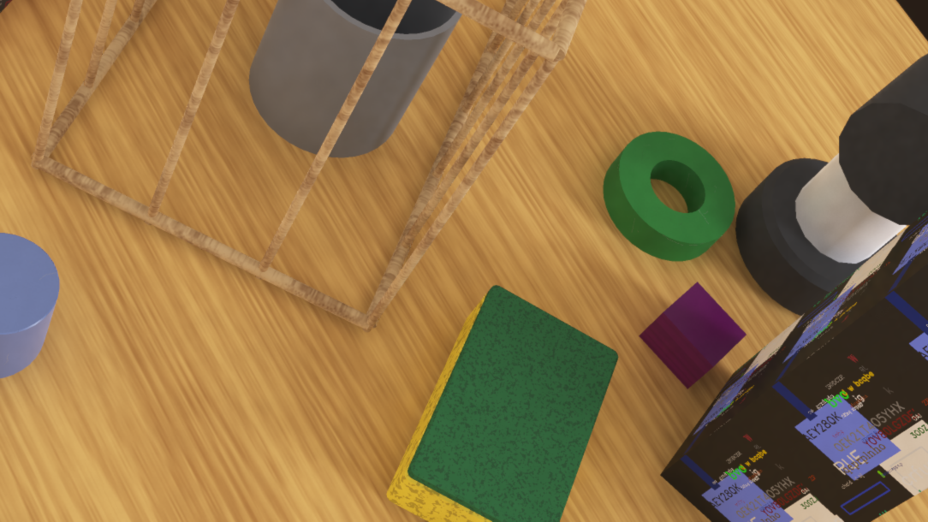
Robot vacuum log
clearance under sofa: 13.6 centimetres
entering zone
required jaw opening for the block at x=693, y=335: 3.9 centimetres.
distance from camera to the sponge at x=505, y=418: 60 centimetres.
